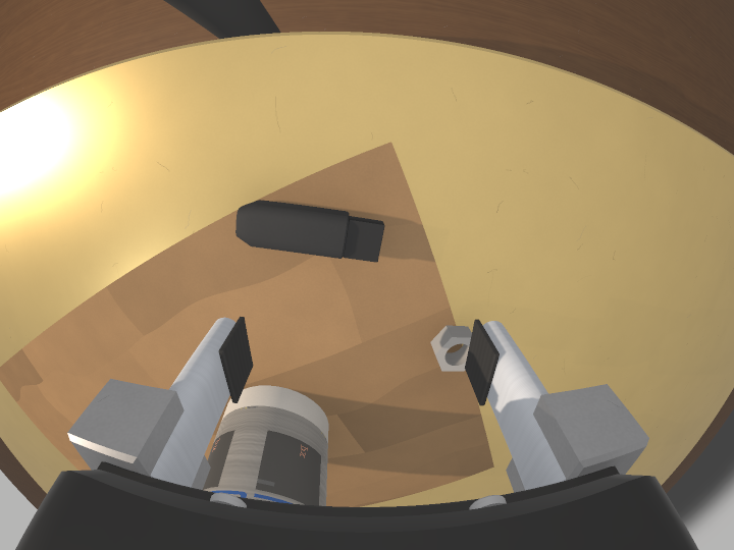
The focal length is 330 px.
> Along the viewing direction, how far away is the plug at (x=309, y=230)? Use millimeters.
112 mm.
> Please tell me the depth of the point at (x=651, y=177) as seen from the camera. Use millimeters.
124 mm.
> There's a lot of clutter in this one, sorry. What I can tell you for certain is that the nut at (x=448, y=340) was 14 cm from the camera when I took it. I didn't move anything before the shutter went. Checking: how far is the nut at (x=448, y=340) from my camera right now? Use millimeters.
140 mm.
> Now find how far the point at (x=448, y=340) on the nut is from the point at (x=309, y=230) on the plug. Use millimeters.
76 mm.
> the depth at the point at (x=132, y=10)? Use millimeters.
584 mm.
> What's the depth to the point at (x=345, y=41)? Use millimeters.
100 mm.
